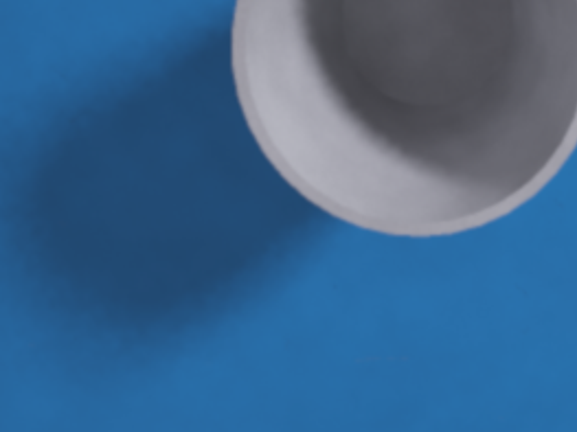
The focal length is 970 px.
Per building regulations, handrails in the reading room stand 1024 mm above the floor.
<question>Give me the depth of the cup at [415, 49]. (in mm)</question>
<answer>289 mm</answer>
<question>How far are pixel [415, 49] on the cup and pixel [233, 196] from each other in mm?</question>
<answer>75 mm</answer>
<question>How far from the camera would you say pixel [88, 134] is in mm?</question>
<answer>319 mm</answer>
